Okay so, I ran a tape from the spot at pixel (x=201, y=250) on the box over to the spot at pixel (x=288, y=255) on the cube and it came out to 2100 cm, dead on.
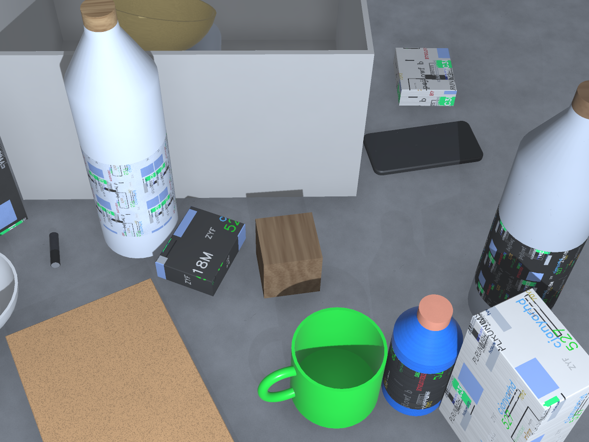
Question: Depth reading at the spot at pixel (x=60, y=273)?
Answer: approximately 90.8 cm

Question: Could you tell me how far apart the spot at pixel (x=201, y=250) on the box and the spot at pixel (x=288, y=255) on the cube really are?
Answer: That 2100 cm doesn't fit this picture. I'd estimate 10.6 cm.

